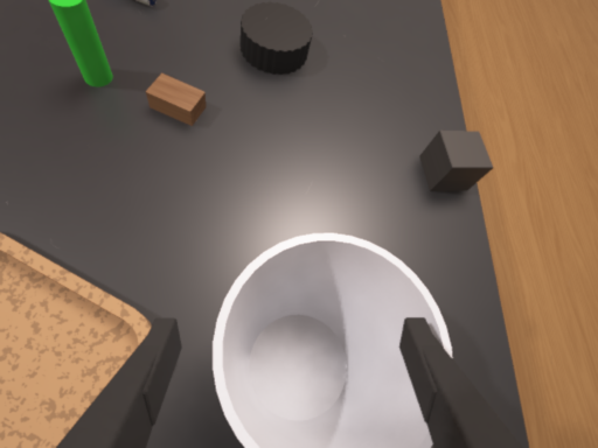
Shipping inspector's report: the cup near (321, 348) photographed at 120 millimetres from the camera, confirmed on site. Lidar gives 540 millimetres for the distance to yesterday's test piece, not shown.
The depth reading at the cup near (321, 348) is 120 millimetres.
